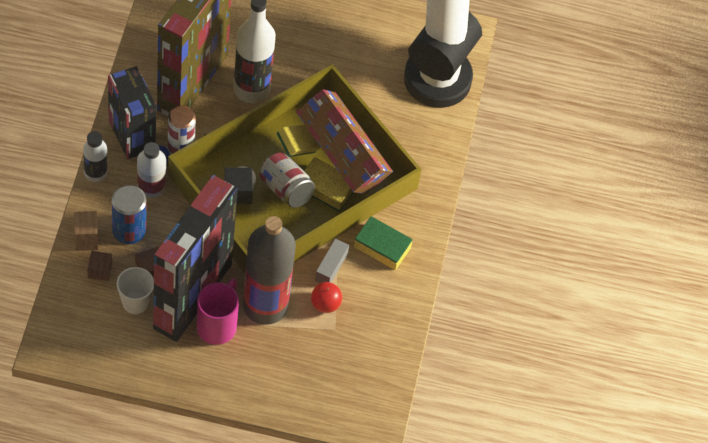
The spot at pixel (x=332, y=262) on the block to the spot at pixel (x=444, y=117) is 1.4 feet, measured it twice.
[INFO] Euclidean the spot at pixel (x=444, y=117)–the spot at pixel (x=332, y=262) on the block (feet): 1.4
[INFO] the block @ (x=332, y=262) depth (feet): 13.7
